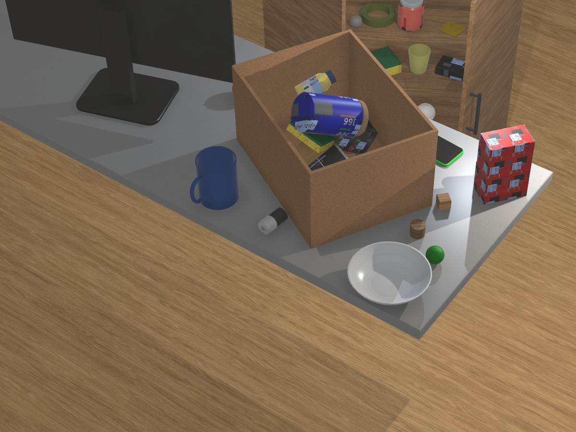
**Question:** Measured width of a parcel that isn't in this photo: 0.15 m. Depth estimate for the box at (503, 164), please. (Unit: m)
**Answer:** Looks like 2.67 m.

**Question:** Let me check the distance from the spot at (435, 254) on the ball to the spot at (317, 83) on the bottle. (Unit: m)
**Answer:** My estimate is 0.47 m.

